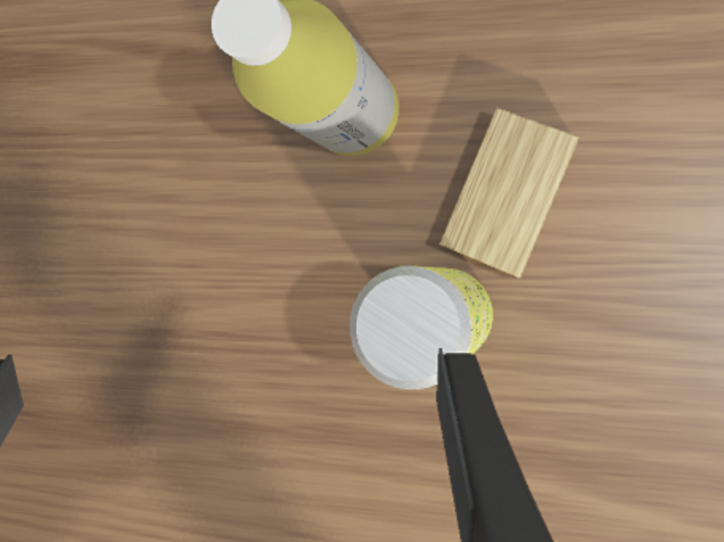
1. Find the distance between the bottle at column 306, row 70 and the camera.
~33.8 centimetres.
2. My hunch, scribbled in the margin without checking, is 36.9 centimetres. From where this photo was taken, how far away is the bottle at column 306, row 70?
~33.8 centimetres.
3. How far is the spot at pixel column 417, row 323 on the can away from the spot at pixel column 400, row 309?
~1 centimetre.
